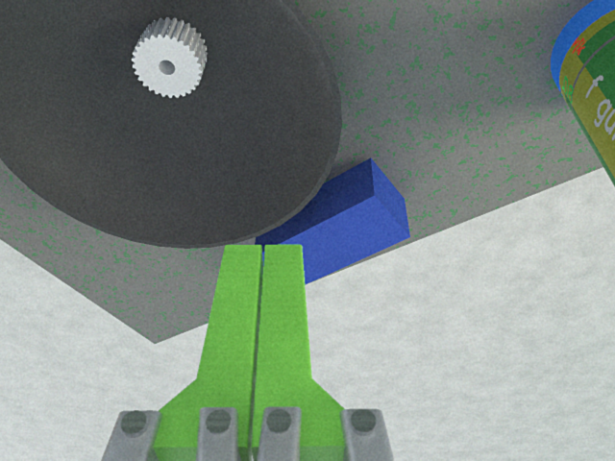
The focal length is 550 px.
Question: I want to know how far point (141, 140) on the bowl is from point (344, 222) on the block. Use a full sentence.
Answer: Going straight from point (141, 140) on the bowl to point (344, 222) on the block covers 12.3 cm.

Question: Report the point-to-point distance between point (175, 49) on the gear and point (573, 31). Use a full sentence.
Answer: As the crow flies, point (175, 49) on the gear to point (573, 31) is 18.3 cm.

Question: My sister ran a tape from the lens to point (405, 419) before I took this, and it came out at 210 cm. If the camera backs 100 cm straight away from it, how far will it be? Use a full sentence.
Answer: That would be 310 cm.

